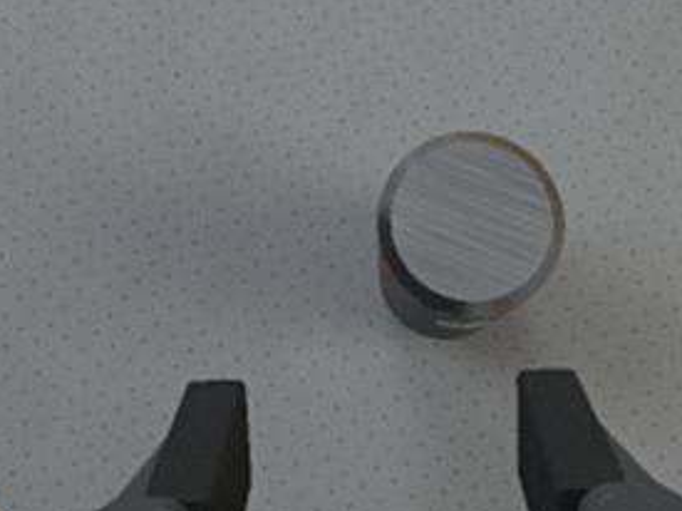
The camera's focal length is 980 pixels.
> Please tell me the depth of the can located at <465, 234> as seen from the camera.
Roughly 271 millimeters
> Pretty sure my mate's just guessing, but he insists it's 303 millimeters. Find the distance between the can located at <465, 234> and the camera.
Roughly 271 millimeters
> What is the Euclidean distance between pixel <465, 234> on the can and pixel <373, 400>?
Roughly 144 millimeters
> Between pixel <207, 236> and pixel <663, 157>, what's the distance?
Roughly 194 millimeters
